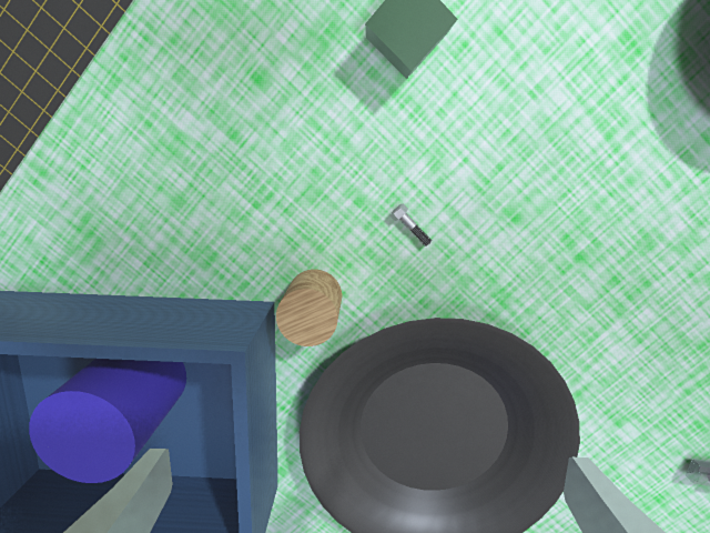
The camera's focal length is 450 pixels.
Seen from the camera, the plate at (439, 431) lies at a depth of 25.7cm.
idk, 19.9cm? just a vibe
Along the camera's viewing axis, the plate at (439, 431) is 25.7cm out.
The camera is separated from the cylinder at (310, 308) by 20.9cm.
